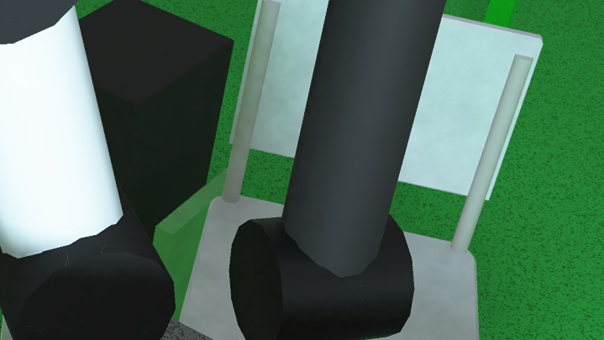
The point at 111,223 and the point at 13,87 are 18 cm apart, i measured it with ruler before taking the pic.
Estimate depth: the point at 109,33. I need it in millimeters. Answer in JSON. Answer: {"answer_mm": 3254}
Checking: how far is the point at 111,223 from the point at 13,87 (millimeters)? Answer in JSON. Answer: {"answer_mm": 180}
